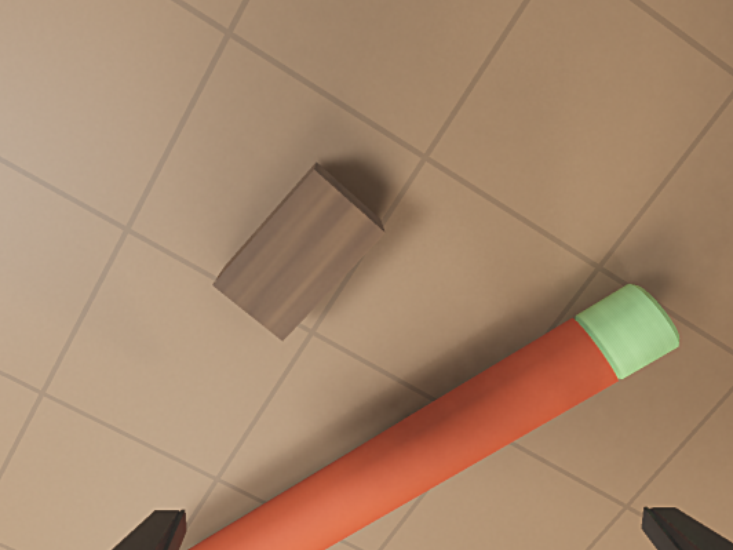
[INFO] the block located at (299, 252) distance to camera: 10.8 cm
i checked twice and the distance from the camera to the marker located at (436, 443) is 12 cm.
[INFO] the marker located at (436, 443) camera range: 12 cm
